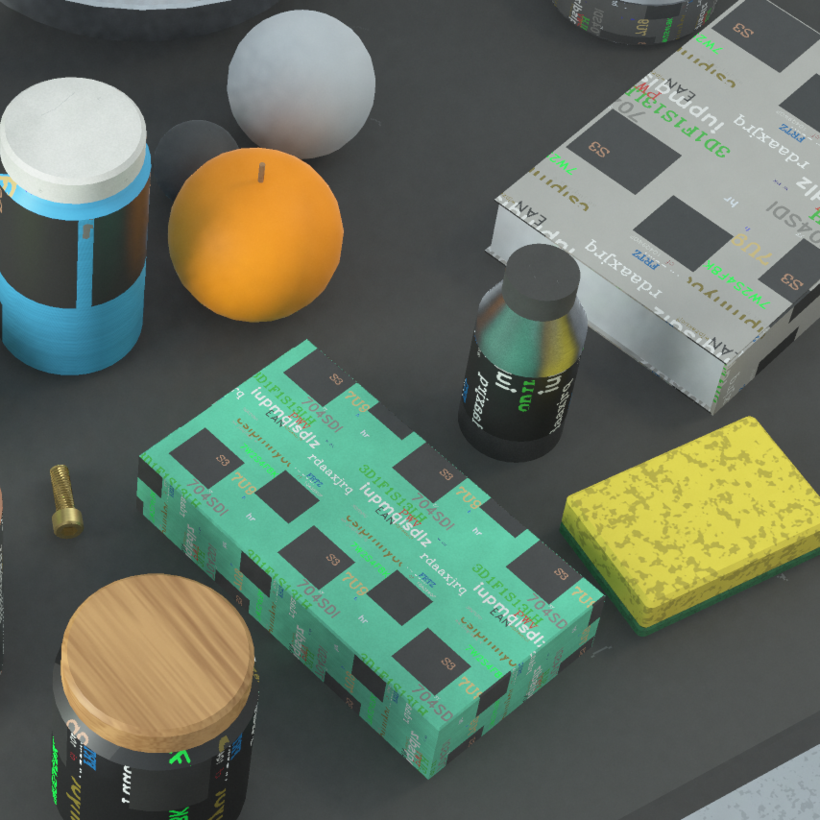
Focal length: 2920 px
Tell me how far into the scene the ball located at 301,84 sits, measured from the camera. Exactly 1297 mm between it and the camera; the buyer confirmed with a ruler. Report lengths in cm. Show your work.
Distance = 129.7 cm (as stated)
There's nothing to calculate: the depth is 129.7 cm.
